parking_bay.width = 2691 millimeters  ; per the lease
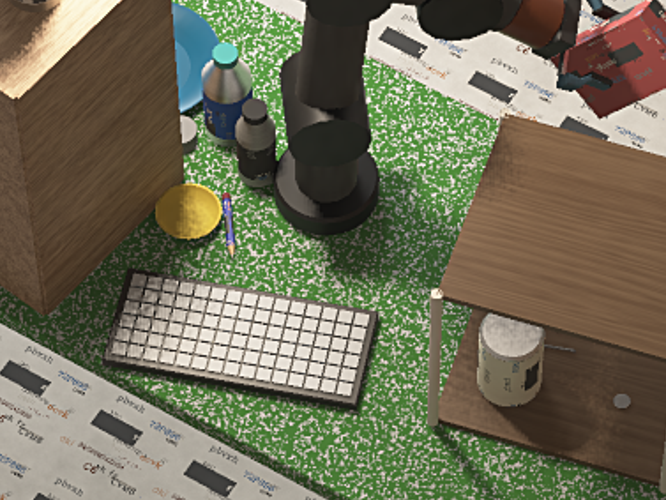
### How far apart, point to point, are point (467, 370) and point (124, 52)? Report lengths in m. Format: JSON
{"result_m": 0.55}

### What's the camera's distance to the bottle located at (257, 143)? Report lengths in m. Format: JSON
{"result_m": 4.33}

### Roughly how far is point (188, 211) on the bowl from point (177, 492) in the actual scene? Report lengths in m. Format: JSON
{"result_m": 0.69}

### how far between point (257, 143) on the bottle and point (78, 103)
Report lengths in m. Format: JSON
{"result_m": 0.33}

